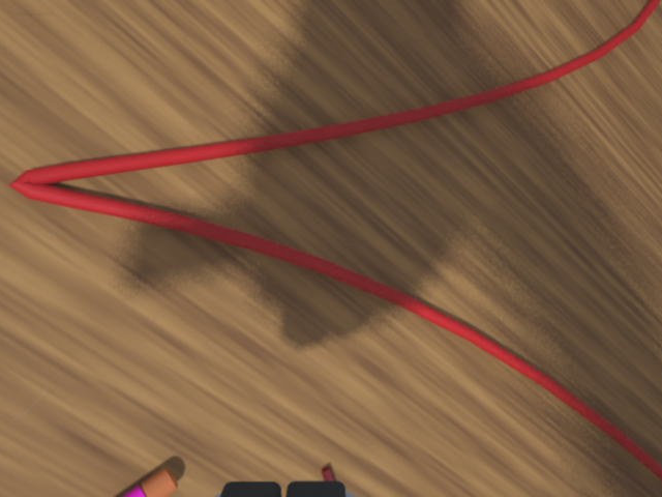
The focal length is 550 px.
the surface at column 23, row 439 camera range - 0.144m.
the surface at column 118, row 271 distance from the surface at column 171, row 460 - 0.057m.
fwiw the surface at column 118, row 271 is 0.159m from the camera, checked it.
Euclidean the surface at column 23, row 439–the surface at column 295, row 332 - 0.083m.
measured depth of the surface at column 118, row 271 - 0.159m.
